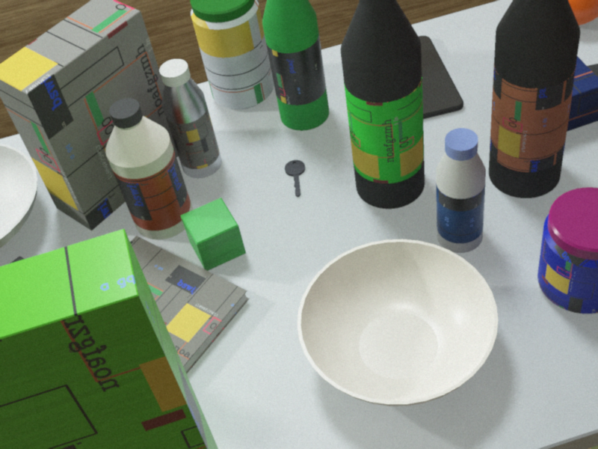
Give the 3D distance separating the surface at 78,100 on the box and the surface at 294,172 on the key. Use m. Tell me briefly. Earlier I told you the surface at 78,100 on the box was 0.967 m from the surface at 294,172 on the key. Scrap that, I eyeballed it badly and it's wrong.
About 0.252 m.
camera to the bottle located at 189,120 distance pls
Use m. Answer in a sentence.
Its depth is about 0.931 m.
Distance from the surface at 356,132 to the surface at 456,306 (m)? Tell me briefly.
Straight line: 0.198 m.
